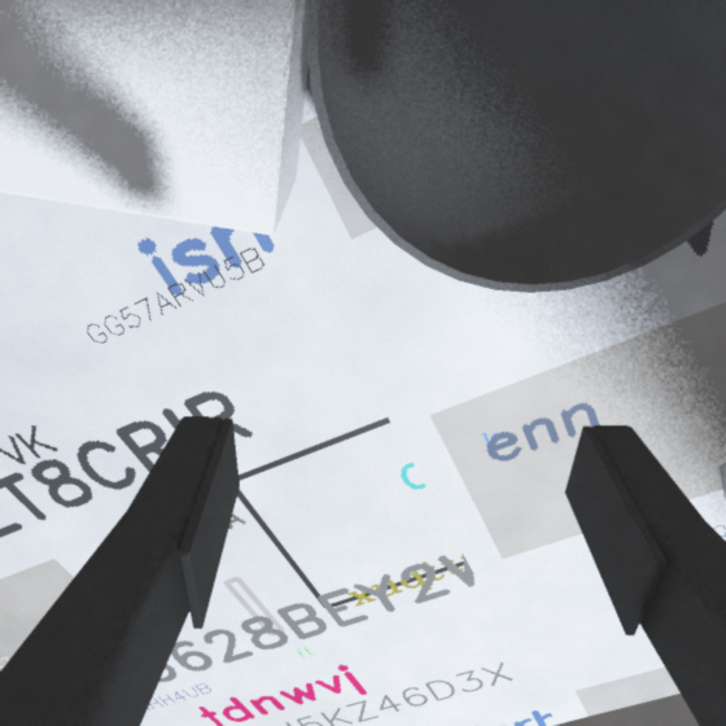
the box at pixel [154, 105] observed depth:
14.6 cm
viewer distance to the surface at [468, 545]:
32.6 cm
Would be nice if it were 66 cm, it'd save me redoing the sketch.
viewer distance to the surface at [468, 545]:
32.6 cm
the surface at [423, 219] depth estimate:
20.2 cm
